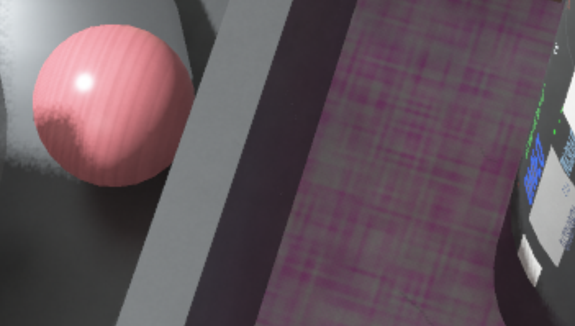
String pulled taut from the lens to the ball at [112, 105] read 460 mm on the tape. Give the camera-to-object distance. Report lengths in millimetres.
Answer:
460 mm.
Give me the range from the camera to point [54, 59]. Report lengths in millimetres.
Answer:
Approximately 470 mm.
